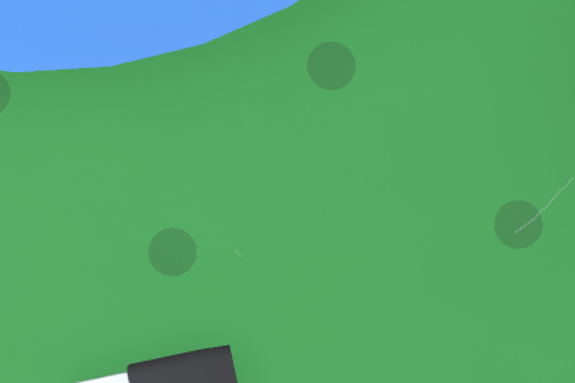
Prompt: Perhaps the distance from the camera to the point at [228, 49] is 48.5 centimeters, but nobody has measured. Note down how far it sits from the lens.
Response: about 61.8 centimeters

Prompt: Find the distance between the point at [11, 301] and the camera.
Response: about 61.4 centimeters

